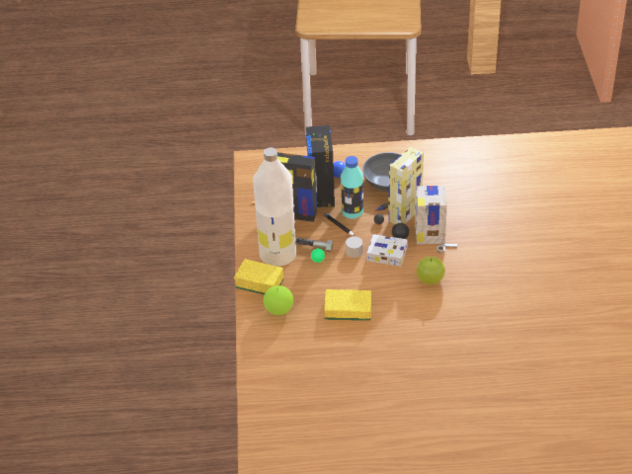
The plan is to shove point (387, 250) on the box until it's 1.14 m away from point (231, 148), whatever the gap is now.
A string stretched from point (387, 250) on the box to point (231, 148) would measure 1.86 m.
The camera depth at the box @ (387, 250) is 3 m.
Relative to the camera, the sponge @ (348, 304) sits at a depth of 2.87 m.
